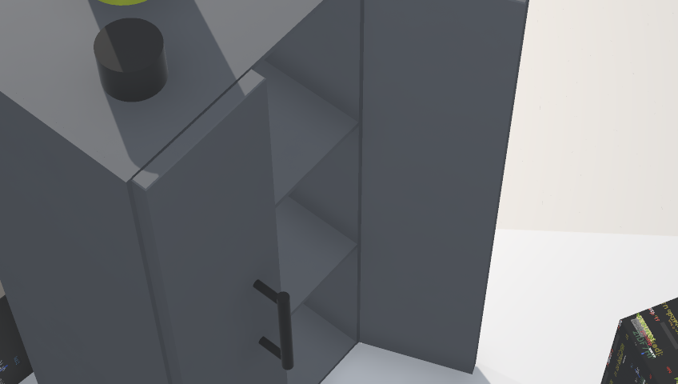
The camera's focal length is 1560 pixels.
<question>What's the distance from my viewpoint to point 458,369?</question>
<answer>~162.2 centimeters</answer>
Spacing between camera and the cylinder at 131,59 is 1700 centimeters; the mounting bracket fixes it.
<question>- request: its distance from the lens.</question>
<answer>1700 centimeters can't be right. It looks like about 106.3 centimeters.</answer>
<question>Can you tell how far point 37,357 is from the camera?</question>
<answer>~152.6 centimeters</answer>
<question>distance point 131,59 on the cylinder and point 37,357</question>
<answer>~54.9 centimeters</answer>
